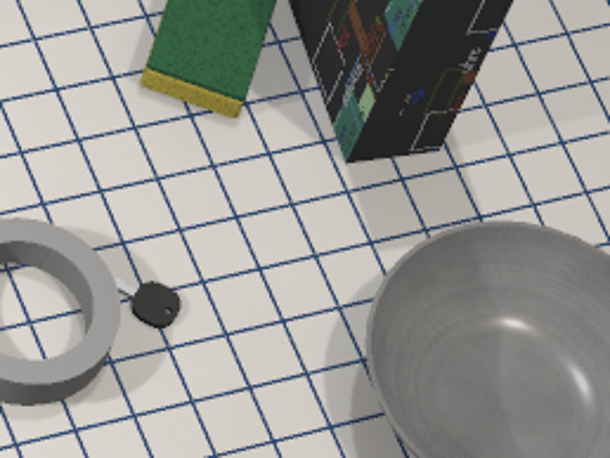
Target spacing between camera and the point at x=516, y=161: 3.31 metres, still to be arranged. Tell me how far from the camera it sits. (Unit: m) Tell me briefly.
Depth: 2.72 metres.

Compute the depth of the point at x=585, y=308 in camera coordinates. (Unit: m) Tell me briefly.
Roughly 2.65 metres from the viewpoint.

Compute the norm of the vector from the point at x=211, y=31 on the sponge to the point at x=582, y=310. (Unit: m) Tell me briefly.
Around 0.27 metres.

